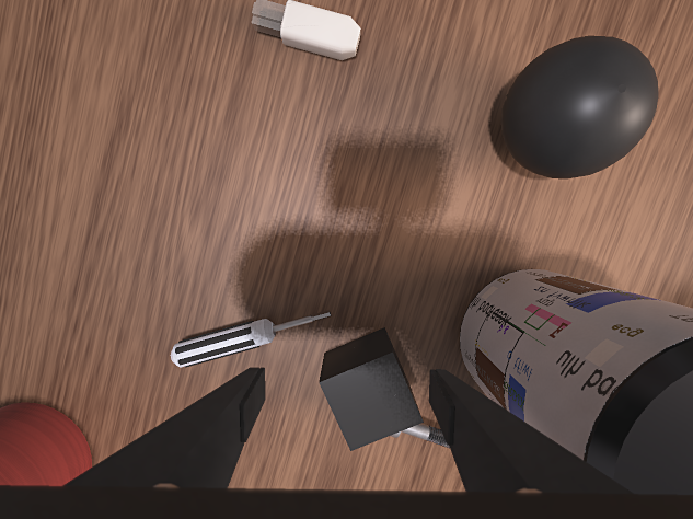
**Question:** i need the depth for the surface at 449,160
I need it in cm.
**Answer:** 18.5

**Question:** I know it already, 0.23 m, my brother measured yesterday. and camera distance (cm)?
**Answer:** 23

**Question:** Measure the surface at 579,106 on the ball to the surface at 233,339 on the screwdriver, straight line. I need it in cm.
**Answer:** 22.6

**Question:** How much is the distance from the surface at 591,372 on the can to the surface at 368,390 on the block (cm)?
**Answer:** 11.2

